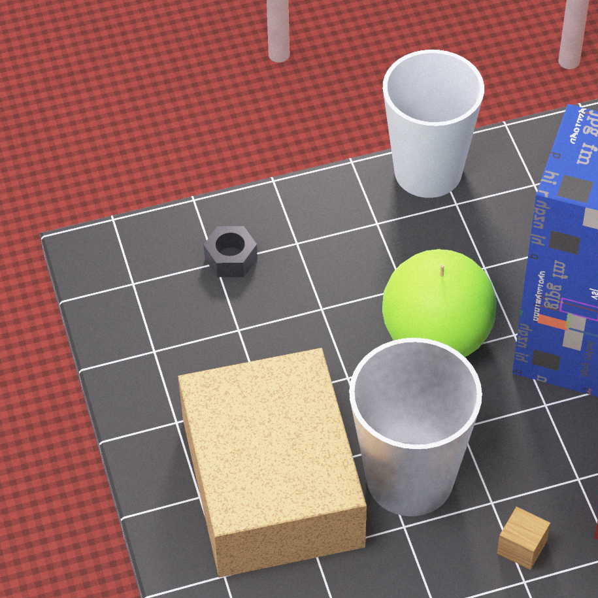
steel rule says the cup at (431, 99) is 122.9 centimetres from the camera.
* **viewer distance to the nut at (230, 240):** 121.1 centimetres
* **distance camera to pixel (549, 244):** 105.3 centimetres
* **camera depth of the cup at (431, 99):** 122.9 centimetres
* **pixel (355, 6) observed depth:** 231.3 centimetres
